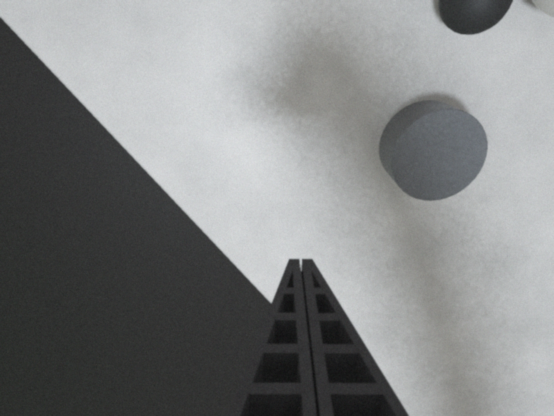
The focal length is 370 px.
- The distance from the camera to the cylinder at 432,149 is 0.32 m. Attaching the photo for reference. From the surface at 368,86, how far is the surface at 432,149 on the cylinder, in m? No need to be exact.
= 0.08
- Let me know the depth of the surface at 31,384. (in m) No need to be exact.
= 1.97
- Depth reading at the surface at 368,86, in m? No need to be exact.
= 0.34
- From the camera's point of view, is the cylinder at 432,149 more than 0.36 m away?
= no
